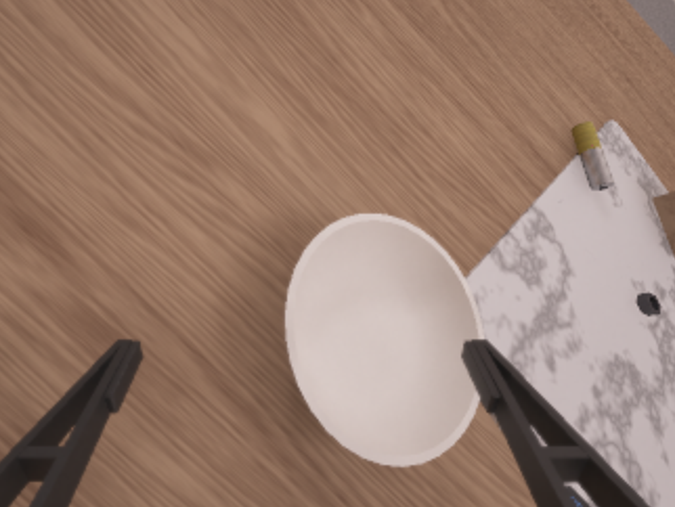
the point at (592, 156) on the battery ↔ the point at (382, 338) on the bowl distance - 23.2 centimetres
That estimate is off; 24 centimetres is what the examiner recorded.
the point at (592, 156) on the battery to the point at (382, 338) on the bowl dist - 24 centimetres
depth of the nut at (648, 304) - 29.9 centimetres
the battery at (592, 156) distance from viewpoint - 31.6 centimetres
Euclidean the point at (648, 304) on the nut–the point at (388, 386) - 22.2 centimetres
